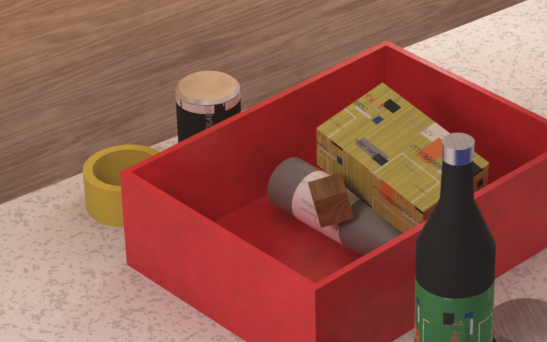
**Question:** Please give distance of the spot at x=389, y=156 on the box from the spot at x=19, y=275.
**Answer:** 1.4 ft

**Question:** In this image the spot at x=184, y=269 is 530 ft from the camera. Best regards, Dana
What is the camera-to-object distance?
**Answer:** It looks closer to 7.4 ft, so I'd double-check that 530 ft.

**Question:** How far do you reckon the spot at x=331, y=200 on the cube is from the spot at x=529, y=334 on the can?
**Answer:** 0.9 ft

